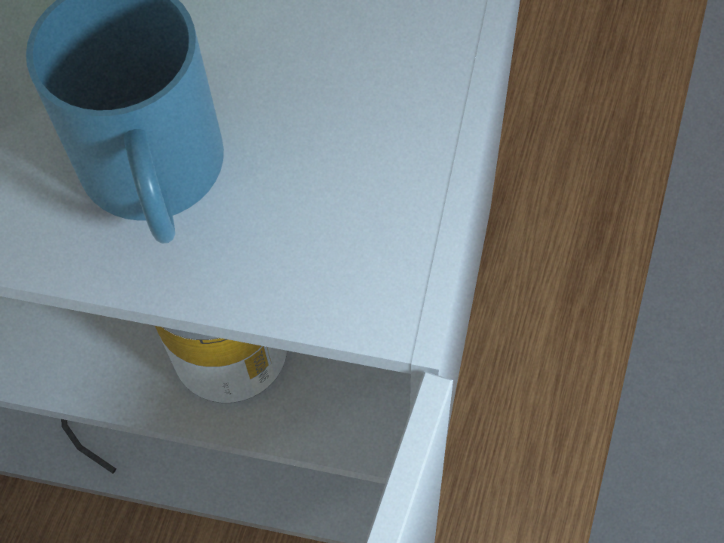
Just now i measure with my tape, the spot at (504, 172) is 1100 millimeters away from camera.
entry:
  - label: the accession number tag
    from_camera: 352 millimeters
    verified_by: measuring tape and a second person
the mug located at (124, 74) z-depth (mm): 614
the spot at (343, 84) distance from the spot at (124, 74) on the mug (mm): 117
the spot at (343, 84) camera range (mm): 640
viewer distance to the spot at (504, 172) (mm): 1100
